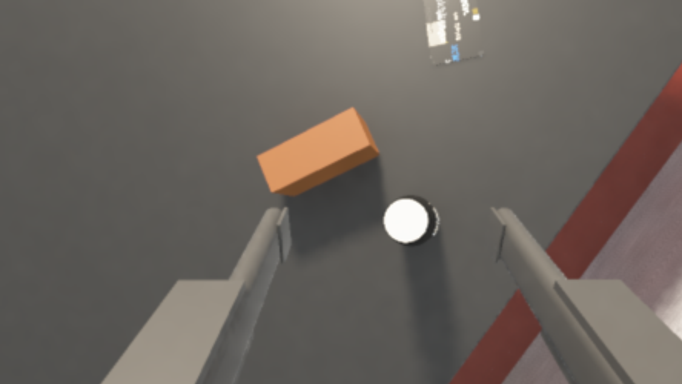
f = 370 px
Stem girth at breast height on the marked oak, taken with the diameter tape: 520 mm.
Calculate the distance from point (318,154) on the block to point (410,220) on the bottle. 140 mm
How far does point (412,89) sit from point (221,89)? 231 mm
